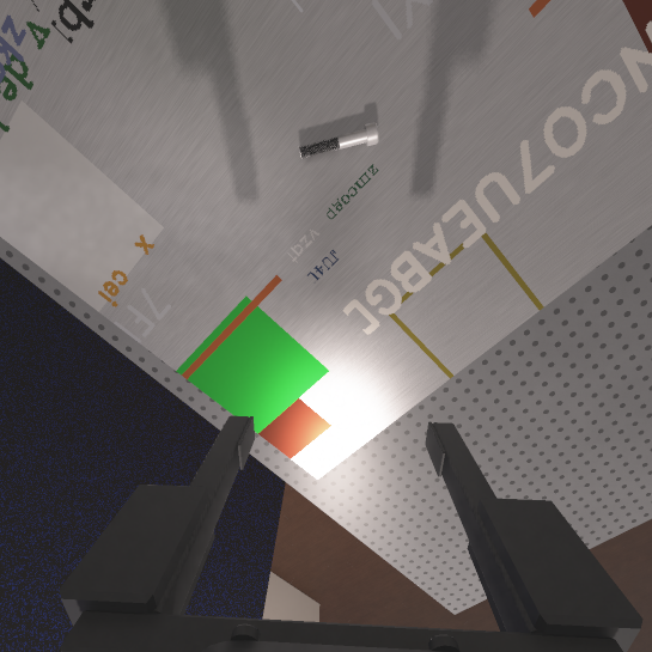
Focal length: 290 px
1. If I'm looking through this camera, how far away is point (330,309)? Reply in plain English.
Point (330,309) sits 0.18 meters from the camera.
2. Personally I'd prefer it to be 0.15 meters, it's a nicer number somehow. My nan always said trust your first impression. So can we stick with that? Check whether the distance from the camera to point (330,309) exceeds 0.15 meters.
yes
